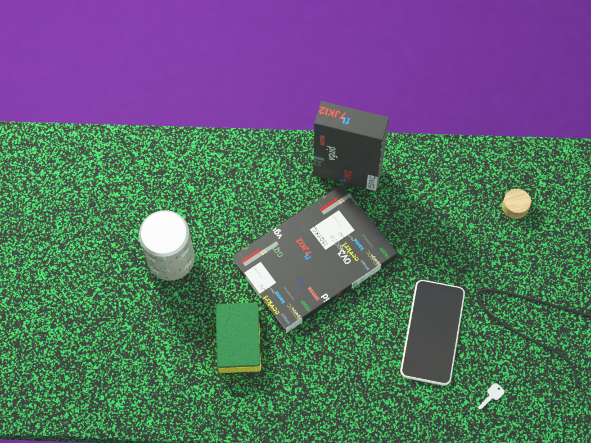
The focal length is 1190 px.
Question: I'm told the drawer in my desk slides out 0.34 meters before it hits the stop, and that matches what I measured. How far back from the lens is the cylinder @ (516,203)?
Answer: The depth is 1.86 meters.

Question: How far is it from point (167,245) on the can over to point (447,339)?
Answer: Roughly 0.44 meters.

